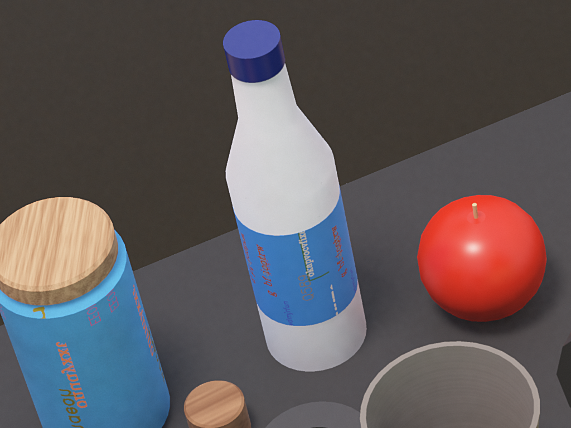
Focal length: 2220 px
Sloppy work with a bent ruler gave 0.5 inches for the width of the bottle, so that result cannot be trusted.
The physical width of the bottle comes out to 2.3 inches.
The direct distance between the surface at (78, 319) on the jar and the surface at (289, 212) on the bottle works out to 5 inches.
